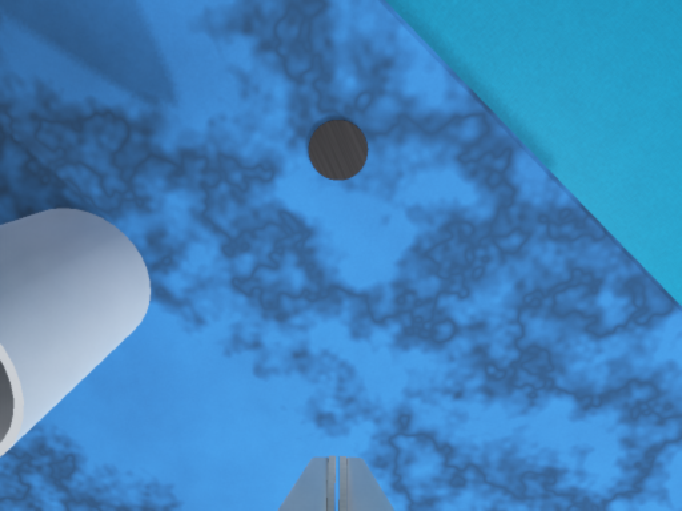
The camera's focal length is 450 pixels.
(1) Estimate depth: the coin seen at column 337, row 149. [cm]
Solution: about 18.1 cm
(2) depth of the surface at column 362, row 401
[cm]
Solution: about 22.1 cm
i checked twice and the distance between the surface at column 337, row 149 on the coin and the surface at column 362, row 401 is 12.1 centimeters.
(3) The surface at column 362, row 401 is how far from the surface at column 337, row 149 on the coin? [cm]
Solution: 12.1 cm
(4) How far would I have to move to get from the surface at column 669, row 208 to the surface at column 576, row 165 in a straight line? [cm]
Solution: about 21.2 cm
